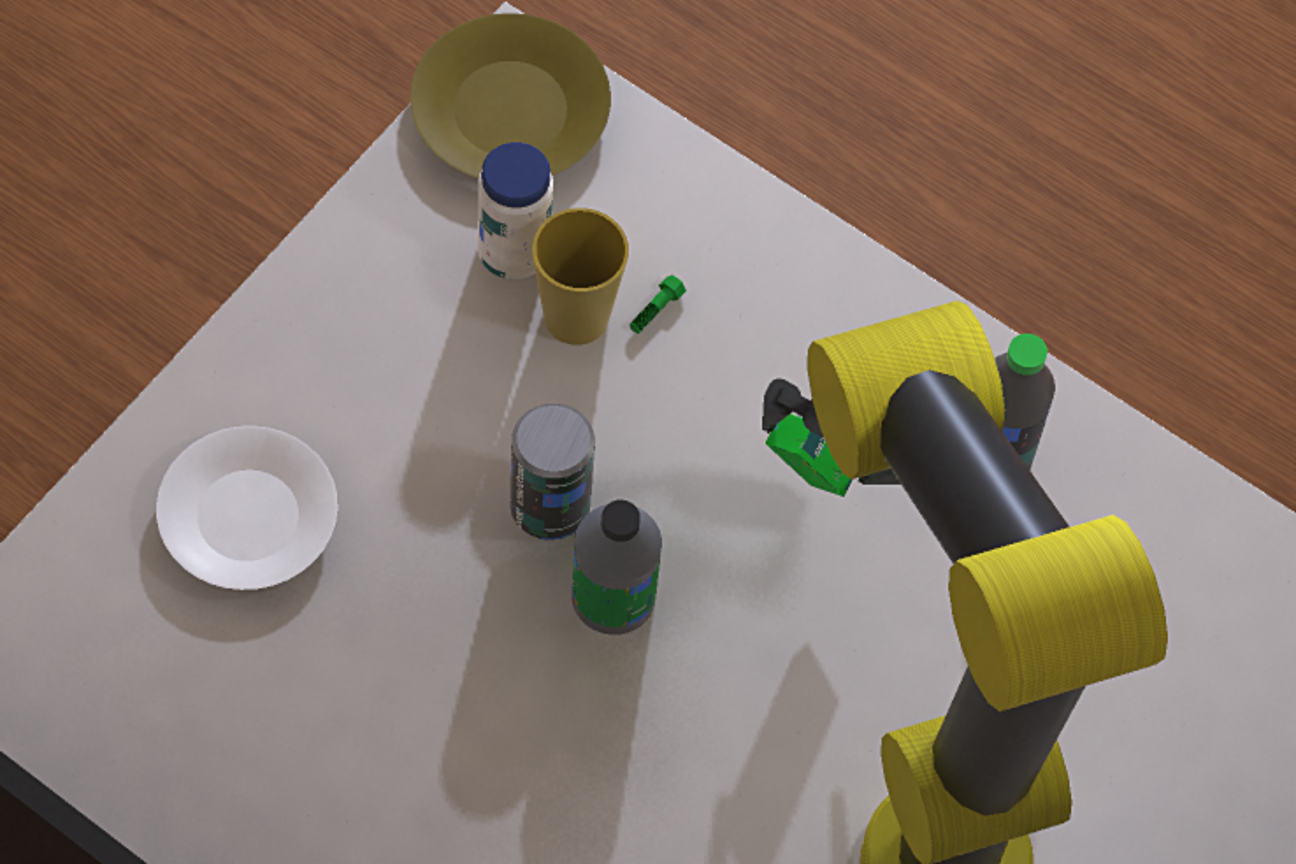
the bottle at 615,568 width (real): 6 cm
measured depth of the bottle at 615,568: 274 cm
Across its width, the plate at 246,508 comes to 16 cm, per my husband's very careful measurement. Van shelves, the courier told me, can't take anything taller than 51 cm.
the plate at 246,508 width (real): 16 cm
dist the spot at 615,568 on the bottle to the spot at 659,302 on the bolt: 34 cm
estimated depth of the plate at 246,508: 317 cm
